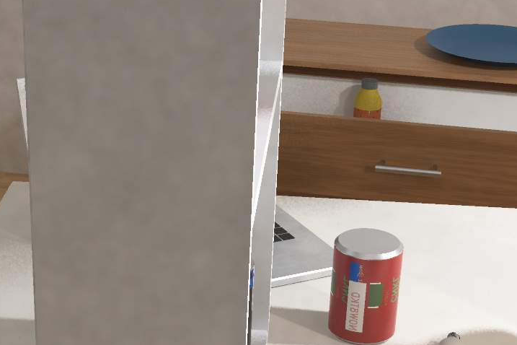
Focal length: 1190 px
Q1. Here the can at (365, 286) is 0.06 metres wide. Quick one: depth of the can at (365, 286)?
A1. about 1.04 metres

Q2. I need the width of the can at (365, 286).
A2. 0.06 metres

